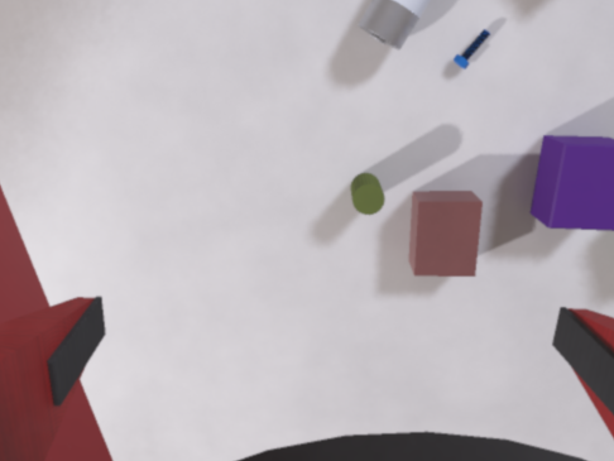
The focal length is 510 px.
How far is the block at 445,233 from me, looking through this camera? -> 29.4 centimeters
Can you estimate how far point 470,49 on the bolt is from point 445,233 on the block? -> 10.1 centimeters
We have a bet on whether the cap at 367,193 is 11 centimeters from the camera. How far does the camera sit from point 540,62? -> 28.3 centimeters
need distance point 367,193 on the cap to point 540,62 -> 11.8 centimeters
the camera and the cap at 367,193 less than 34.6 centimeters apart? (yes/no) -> Yes
